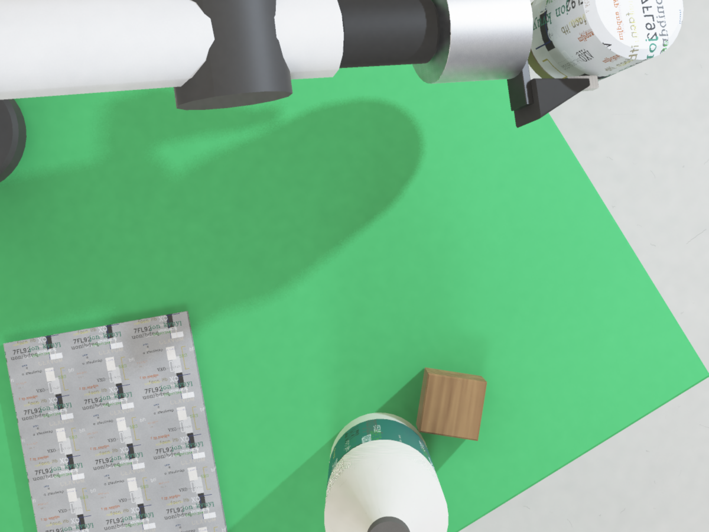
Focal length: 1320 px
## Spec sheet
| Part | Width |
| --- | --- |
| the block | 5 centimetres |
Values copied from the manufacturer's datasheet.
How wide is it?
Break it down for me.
True span ≈ 5.0 cm, as given
No estimate is needed, so the answer is 5.0 cm.
